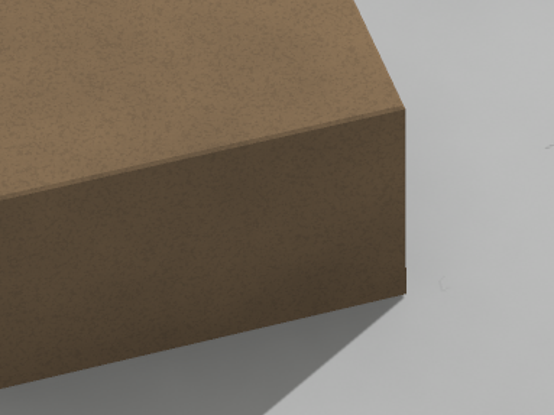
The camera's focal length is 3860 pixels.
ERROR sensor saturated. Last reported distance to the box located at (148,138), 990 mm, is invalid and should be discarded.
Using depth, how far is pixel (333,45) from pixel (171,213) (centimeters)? approximately 6.2 centimeters
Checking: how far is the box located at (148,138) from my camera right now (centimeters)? approximately 97.9 centimeters
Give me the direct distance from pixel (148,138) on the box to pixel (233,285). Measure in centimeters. approximately 5.4 centimeters
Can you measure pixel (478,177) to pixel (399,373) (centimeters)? approximately 7.7 centimeters
